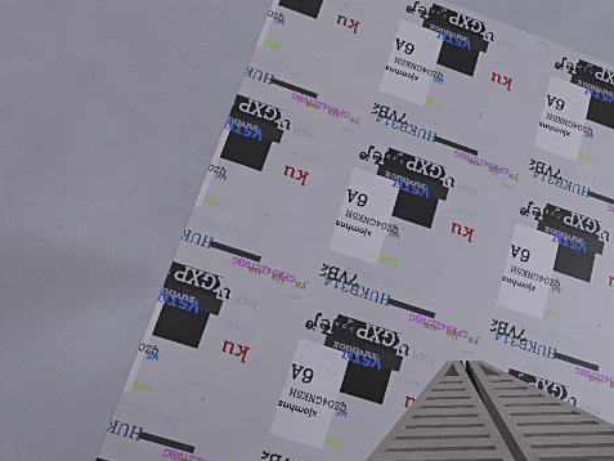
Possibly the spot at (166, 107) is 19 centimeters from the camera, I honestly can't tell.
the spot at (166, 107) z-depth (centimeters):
23
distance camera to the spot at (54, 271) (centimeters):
21
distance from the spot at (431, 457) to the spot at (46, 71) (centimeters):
21
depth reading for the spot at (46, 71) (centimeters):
23
